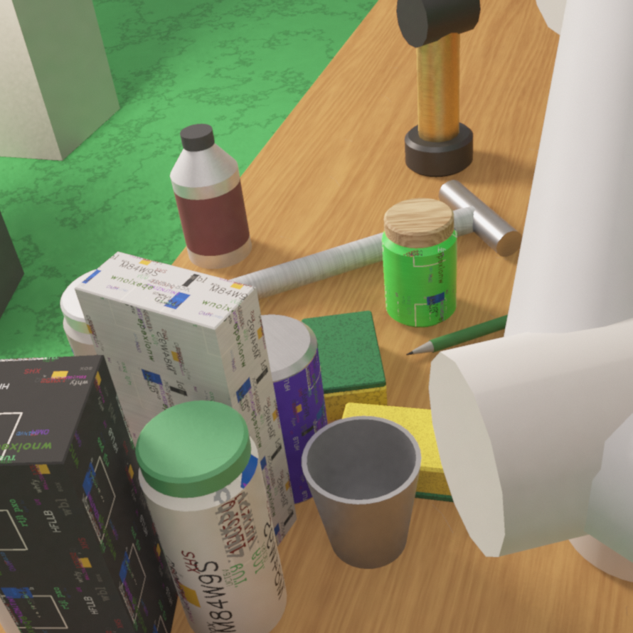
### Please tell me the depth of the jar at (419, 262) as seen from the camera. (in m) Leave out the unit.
0.668

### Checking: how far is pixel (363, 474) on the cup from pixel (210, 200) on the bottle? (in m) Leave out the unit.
0.333

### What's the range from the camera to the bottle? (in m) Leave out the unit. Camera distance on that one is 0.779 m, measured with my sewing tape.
0.779

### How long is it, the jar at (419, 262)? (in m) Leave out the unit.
0.105

